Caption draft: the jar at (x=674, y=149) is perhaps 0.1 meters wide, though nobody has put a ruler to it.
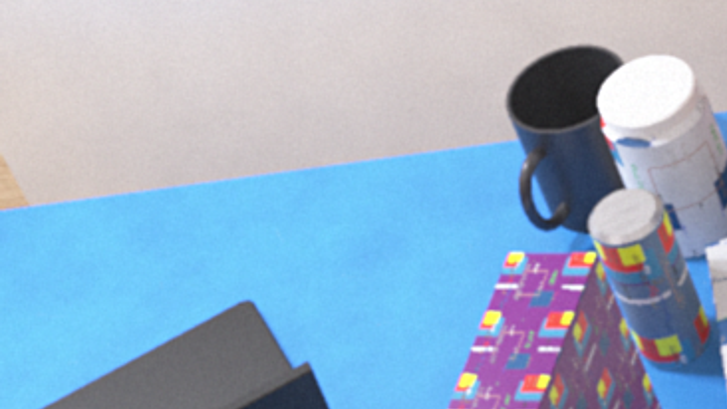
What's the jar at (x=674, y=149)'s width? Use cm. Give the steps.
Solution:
Depth: about 291.2 cm
Edges: (622, 175), (721, 138)
Span in the image = sqrt((721 - 622)^2 + (175 - 138)^2) = 106 px
Focal length: about 4130 px
True span = depth * span in the image / focal length = 291.2 * 106 / 4130 = 7.5 cm
